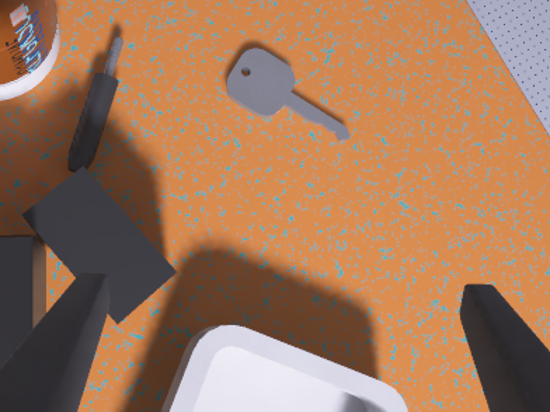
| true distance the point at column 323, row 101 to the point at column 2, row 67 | 0.131 metres |
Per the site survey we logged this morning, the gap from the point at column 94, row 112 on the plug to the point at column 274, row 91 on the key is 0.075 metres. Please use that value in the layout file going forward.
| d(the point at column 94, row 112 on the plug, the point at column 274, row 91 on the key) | 0.075 metres |
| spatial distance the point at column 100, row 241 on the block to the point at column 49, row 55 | 0.081 metres |
